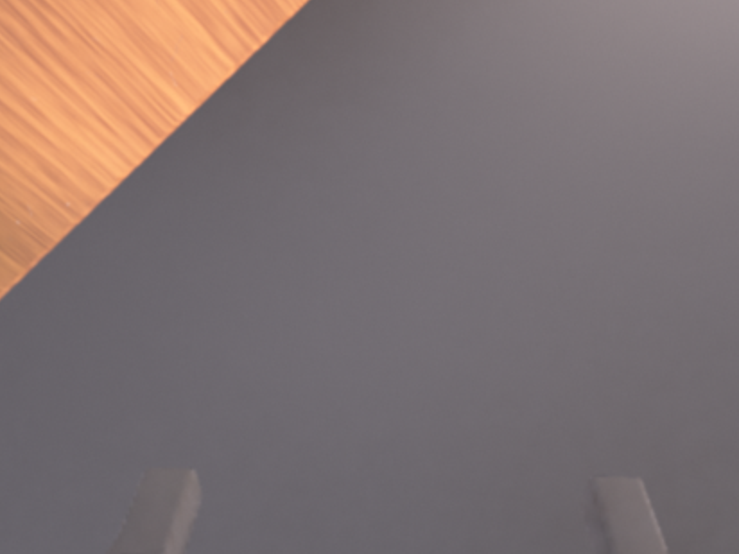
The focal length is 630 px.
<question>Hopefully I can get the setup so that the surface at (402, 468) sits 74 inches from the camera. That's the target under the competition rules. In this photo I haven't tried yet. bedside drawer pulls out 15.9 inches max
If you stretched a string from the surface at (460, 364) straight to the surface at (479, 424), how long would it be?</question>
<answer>Going straight from the surface at (460, 364) to the surface at (479, 424) covers 6.2 inches.</answer>
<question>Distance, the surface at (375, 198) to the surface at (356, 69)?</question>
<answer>A straight line from the surface at (375, 198) to the surface at (356, 69) would be 7.8 inches long.</answer>
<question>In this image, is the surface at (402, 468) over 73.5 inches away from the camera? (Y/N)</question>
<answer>N.</answer>
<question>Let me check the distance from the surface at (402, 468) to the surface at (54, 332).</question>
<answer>Measured in 3D, the distance from the surface at (402, 468) to the surface at (54, 332) is 28.9 inches.</answer>
